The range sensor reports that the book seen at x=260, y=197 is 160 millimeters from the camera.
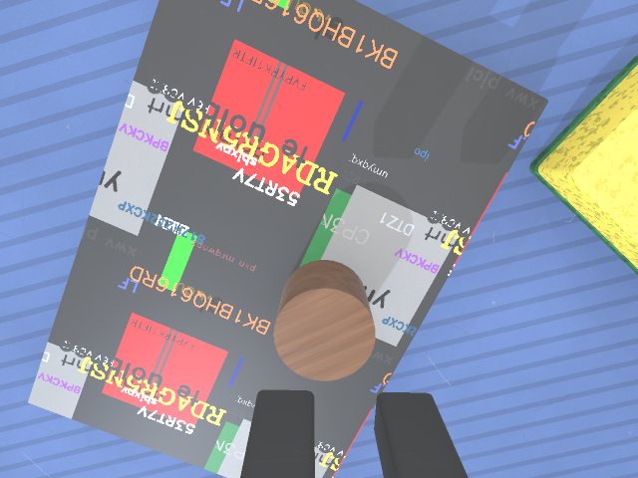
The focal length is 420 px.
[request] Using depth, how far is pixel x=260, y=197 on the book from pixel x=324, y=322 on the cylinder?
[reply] It comes to 54 millimeters.
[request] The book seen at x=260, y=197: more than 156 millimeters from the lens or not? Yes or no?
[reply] Yes.
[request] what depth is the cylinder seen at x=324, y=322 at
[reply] 139 millimeters.
